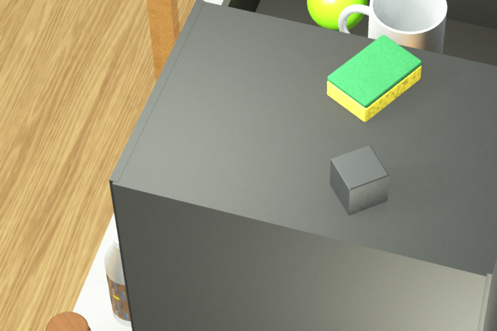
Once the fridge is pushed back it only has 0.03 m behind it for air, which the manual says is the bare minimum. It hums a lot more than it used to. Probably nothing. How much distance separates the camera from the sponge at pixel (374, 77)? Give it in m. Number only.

1.64

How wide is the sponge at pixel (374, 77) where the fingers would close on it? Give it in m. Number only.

0.06

